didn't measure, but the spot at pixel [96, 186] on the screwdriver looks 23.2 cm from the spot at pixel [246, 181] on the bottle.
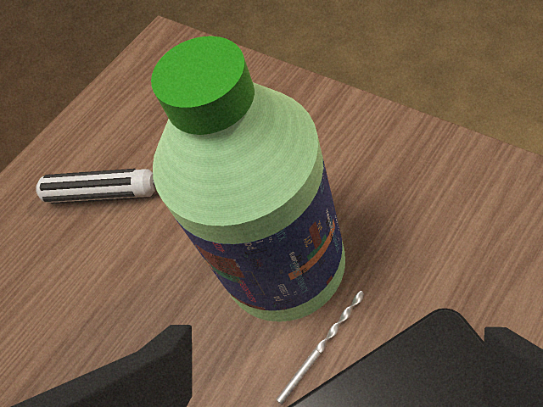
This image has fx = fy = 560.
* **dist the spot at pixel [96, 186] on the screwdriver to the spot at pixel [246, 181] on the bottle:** 16.4 cm.
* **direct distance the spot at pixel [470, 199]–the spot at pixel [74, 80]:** 125.8 cm.
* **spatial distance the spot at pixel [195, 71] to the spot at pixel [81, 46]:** 137.8 cm.
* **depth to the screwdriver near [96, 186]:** 32.4 cm.
